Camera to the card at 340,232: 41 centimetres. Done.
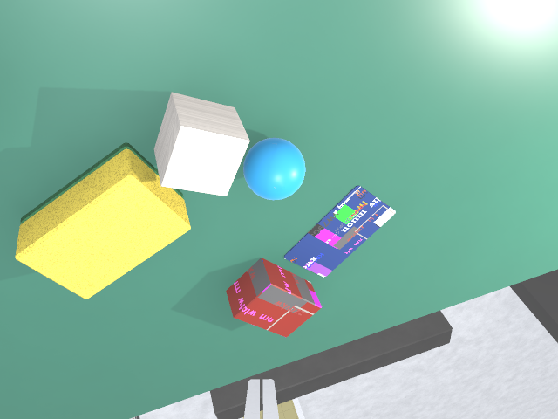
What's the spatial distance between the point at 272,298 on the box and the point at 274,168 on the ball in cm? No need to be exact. 13
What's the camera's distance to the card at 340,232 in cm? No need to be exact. 41
